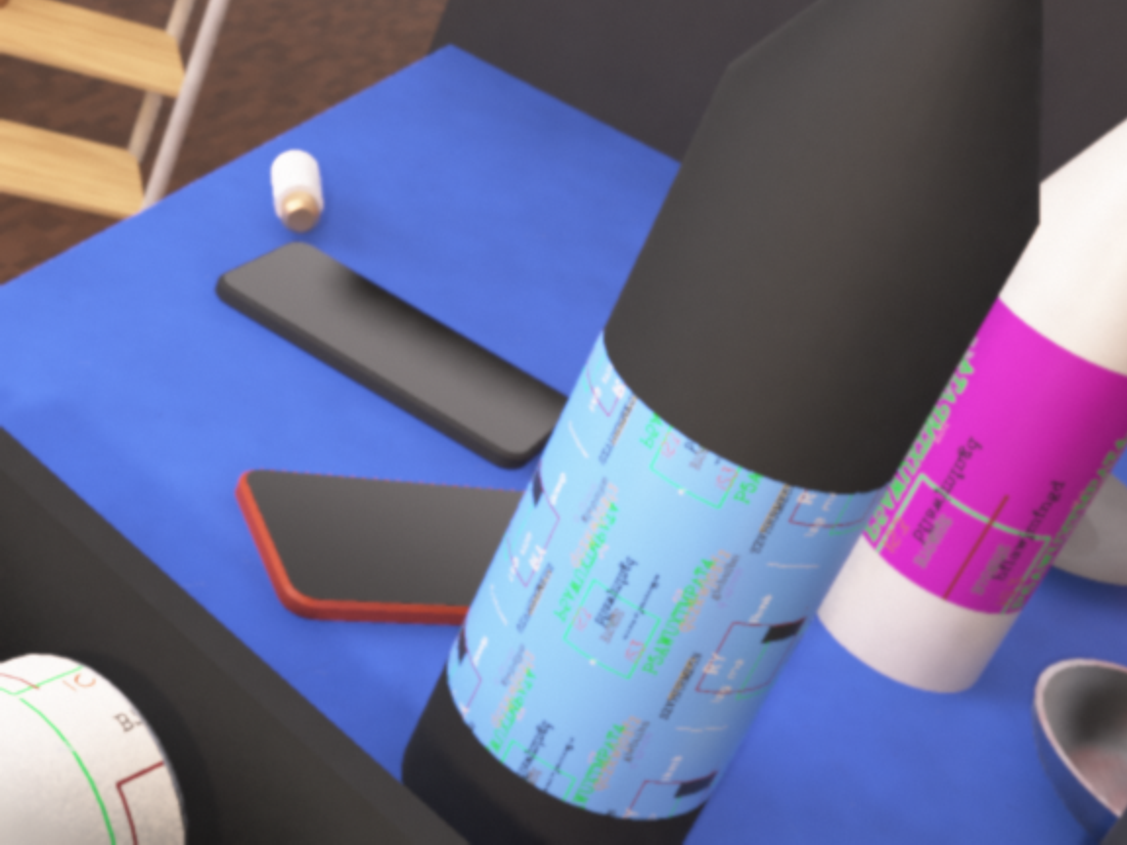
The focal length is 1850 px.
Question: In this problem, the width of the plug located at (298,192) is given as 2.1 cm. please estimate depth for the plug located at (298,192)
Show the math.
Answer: Actual size = 2.1 cm (as stated)
Endpoints: (274, 195), (320, 189)
Size in pixels = sqrt((320 - 274)^2 + (195 - 189)^2) = 46 px
Distance = focal length * actual size / size in pixels = 1850 * 2.1 / 46 = 84.5 cm
